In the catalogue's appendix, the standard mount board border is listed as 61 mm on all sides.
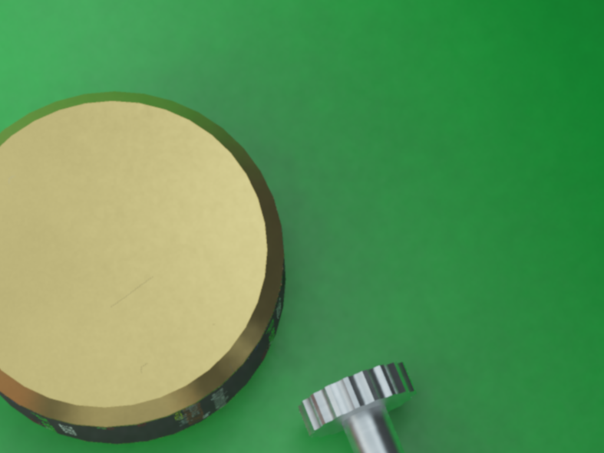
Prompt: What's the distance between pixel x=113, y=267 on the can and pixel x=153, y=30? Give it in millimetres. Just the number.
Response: 83

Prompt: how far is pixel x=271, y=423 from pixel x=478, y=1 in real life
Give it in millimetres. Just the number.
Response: 129

